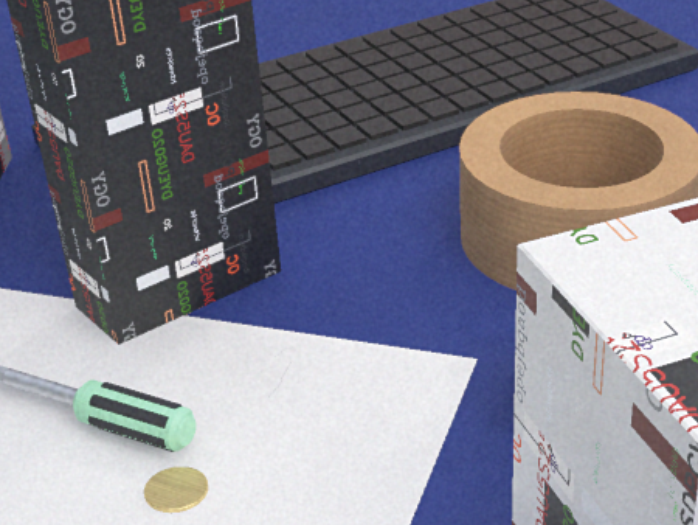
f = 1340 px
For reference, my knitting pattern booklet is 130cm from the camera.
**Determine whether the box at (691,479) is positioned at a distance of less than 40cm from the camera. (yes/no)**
Yes.

